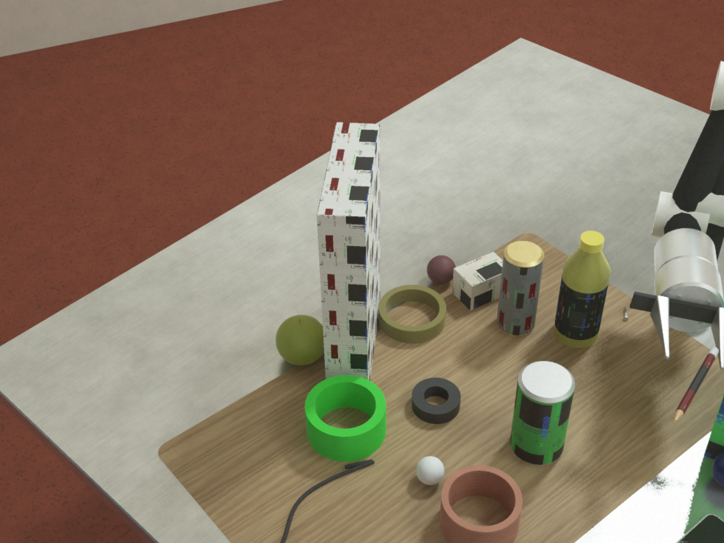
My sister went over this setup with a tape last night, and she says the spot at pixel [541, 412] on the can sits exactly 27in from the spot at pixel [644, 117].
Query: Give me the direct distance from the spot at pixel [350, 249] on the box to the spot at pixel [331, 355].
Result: Around 5.7in
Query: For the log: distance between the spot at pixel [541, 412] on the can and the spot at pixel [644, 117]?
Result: 27in
